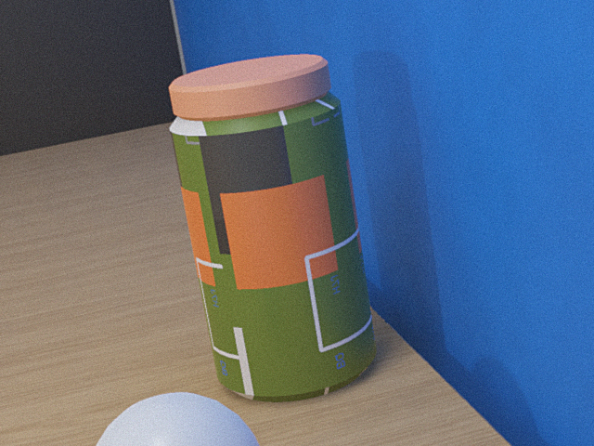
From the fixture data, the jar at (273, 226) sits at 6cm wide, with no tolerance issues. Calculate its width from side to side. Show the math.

Actual size = 6.0 cm (given)
So the width is 6.0 cm.
